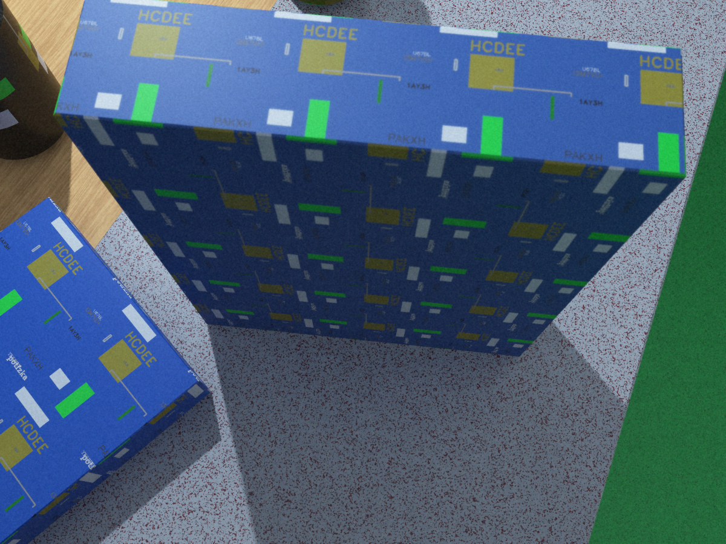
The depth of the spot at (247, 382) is 20.6 in.
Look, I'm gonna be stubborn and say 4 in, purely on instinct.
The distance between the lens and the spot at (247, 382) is 20.6 in.
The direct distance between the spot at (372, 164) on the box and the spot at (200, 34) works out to 3.1 in.
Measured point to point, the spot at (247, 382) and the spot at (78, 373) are 4.3 in apart.
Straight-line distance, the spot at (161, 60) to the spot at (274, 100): 1.7 in.
